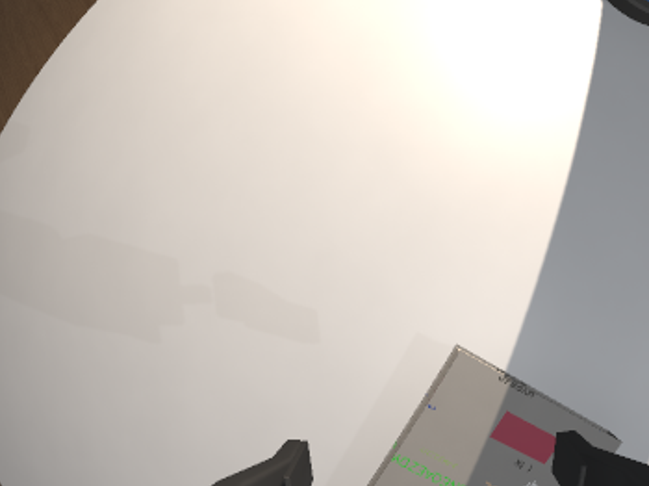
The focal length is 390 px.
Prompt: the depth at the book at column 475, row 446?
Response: Approx. 21.6 centimetres.

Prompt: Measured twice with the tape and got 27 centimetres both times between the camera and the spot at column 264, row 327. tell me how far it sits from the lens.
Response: 27 centimetres.

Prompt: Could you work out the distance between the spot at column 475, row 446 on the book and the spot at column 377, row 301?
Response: Approx. 11.5 centimetres.

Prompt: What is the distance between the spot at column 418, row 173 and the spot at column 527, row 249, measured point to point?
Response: Approx. 8.8 centimetres.

